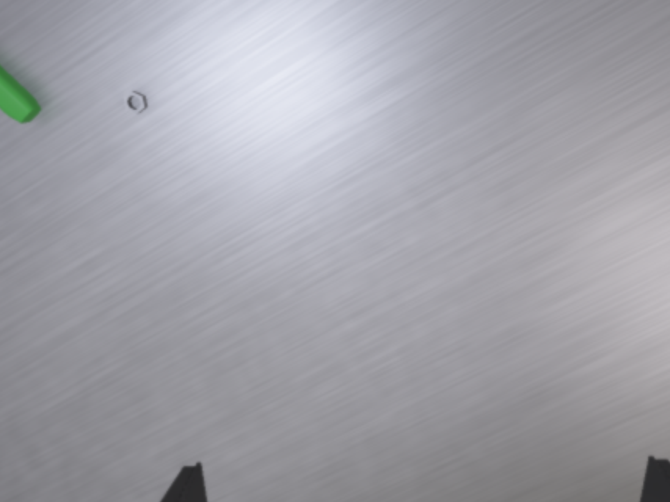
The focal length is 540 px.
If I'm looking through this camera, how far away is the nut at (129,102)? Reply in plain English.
Measured from the camera, the nut at (129,102) is 29.4 cm away.
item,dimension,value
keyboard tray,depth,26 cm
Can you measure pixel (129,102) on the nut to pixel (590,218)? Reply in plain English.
Going straight from pixel (129,102) on the nut to pixel (590,218) covers 26.1 cm.
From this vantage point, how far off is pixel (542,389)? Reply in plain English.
The camera is separated from pixel (542,389) by 34 cm.
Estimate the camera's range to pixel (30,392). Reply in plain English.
The range from the camera to pixel (30,392) is 36.1 cm.
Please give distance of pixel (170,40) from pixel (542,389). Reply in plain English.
As the crow flies, pixel (170,40) to pixel (542,389) is 29.9 cm.
